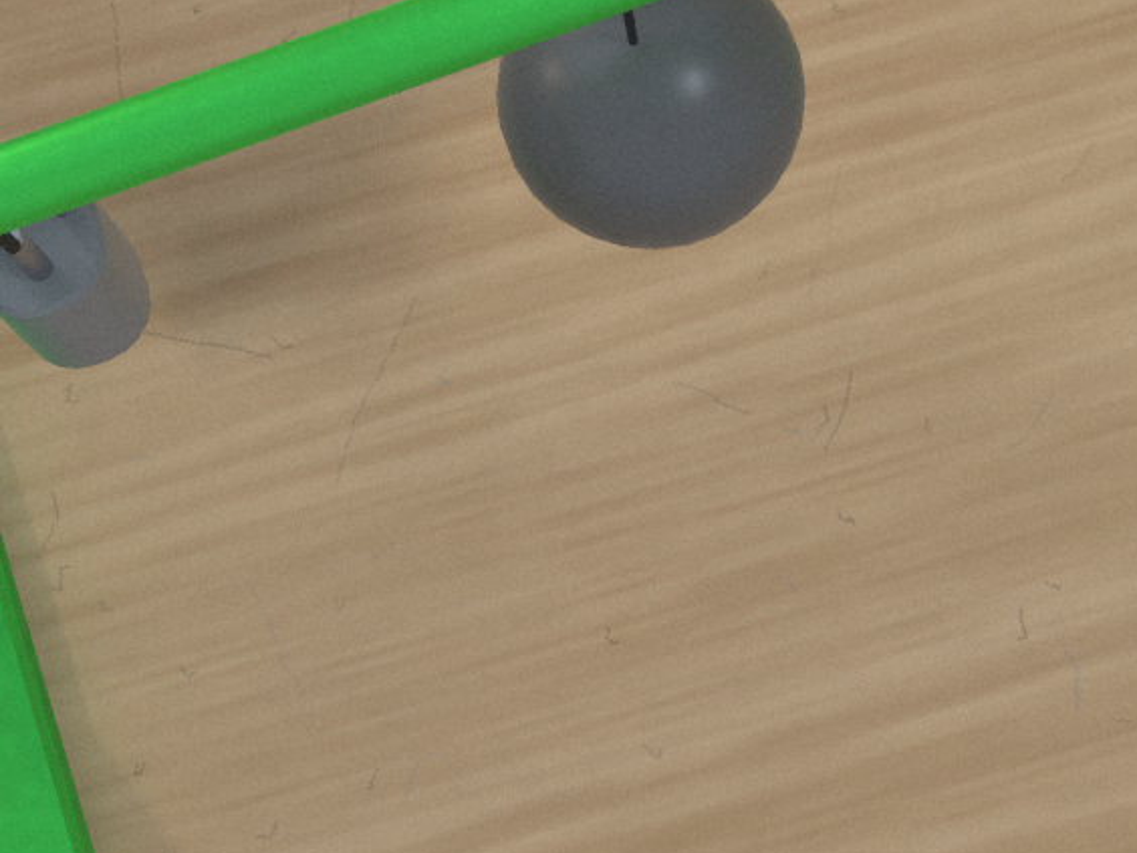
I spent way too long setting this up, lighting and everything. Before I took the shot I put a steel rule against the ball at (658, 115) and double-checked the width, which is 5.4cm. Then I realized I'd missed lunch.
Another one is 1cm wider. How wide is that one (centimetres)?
6.4cm
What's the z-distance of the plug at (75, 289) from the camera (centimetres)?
46cm
